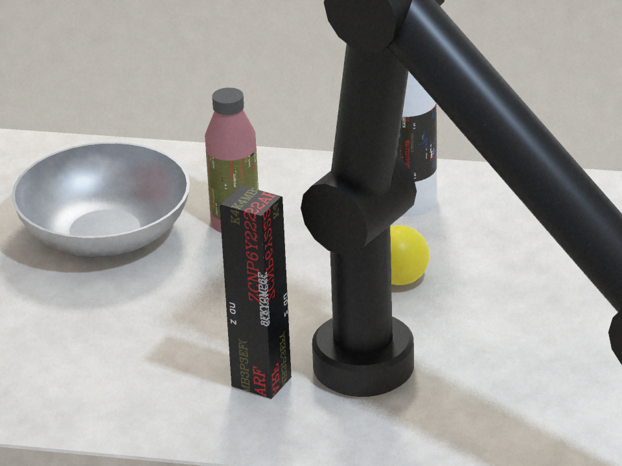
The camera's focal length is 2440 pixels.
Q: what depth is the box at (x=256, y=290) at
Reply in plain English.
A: Measured from the camera, the box at (x=256, y=290) is 2.11 m away.
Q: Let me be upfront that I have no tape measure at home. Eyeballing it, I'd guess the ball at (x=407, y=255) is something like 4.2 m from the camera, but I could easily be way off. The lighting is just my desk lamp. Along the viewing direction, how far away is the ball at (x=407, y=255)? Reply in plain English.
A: Measured from the camera, the ball at (x=407, y=255) is 2.28 m away.
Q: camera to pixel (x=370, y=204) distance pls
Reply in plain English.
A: Seen from the camera, pixel (x=370, y=204) lies at a depth of 2.06 m.
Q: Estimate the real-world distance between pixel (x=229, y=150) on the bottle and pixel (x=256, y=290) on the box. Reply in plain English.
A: A straight line from pixel (x=229, y=150) on the bottle to pixel (x=256, y=290) on the box would be 0.27 m long.
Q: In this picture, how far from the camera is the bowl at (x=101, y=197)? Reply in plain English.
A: The bowl at (x=101, y=197) has a depth from the camera of 2.44 m.
